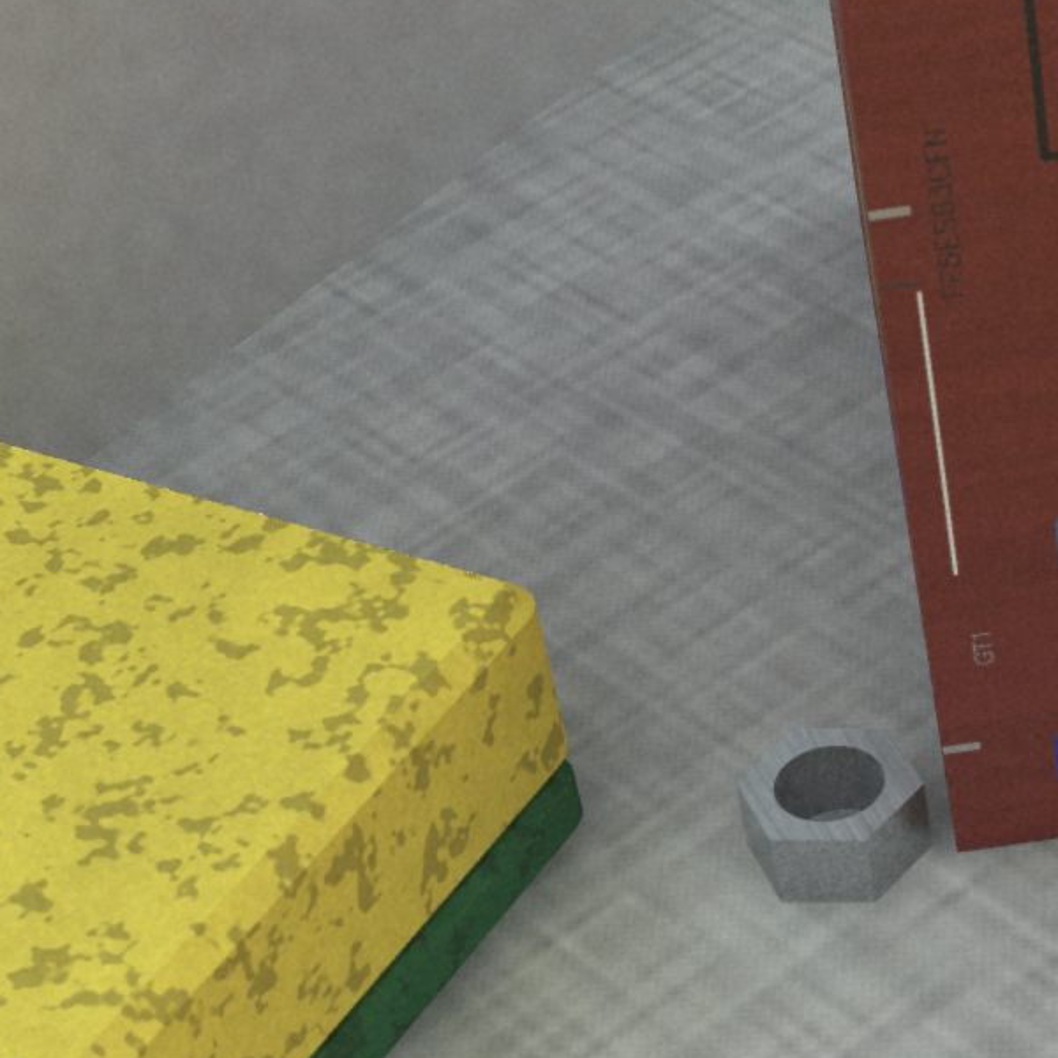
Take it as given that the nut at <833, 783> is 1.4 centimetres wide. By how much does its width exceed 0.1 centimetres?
That comes to 1.3 centimetres.
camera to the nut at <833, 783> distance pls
The nut at <833, 783> is at a depth of 28.2 centimetres.
